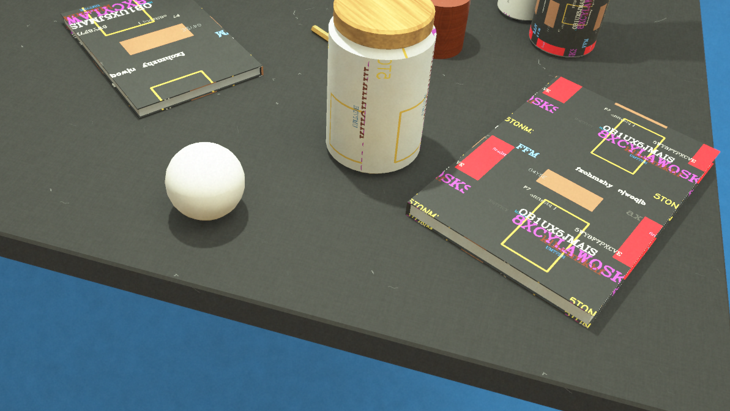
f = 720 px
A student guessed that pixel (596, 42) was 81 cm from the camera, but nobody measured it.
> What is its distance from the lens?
approx. 74 cm
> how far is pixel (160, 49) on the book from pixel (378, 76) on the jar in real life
approx. 26 cm
